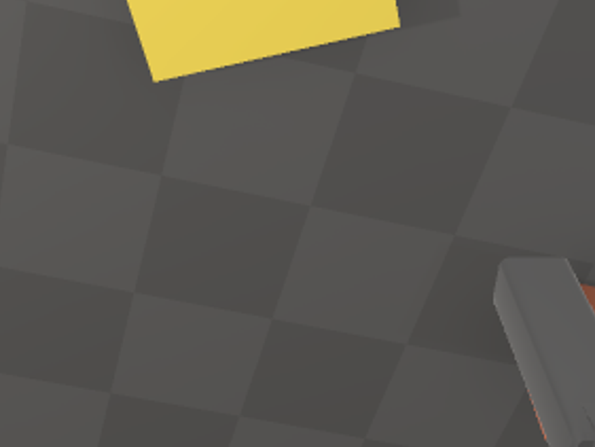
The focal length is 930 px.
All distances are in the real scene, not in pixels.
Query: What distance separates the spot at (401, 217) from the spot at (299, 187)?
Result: They're about 4cm apart.
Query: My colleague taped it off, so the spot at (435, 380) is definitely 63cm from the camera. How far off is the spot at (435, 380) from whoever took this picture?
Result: 63cm from the camera.
